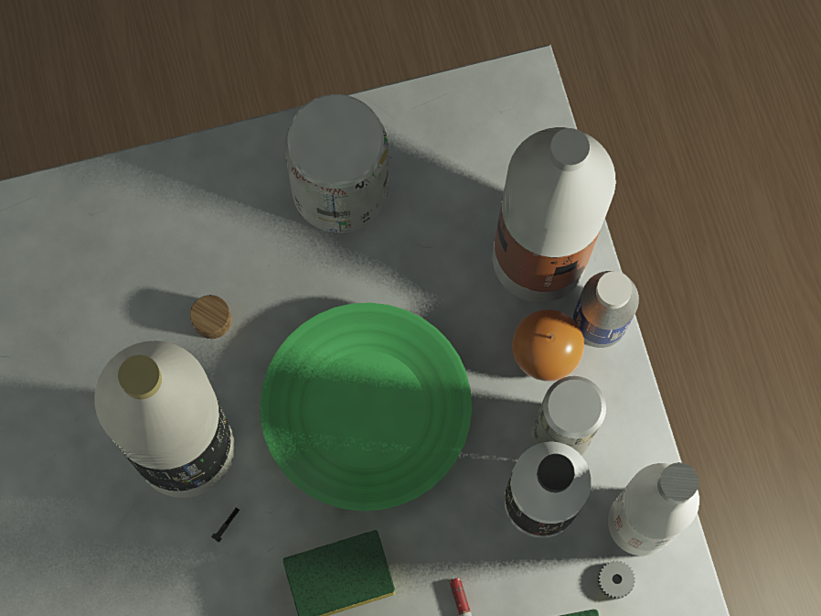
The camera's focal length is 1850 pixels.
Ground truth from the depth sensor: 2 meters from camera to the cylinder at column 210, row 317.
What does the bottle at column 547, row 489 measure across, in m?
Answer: 0.08 meters
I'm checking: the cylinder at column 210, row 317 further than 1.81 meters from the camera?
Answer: yes
